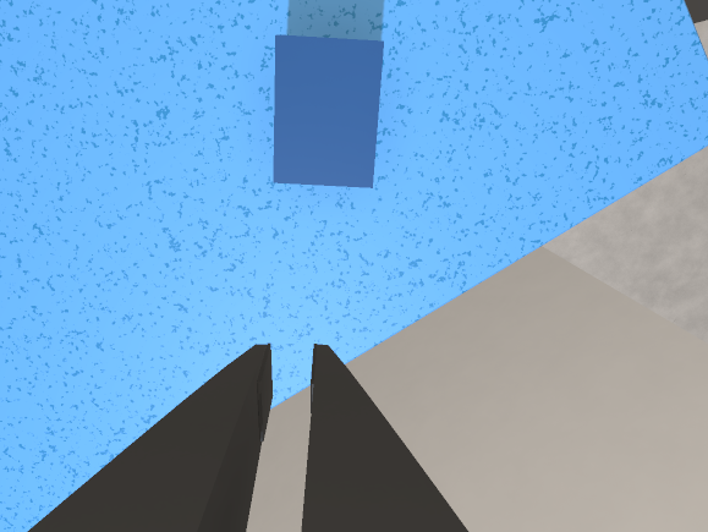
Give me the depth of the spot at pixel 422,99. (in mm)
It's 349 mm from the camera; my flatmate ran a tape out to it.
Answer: 349
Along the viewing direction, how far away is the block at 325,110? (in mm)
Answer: 284
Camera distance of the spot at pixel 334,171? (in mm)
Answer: 295
